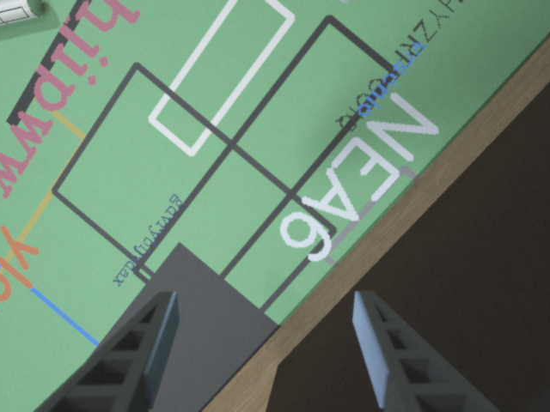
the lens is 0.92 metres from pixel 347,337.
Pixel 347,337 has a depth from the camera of 0.92 metres.
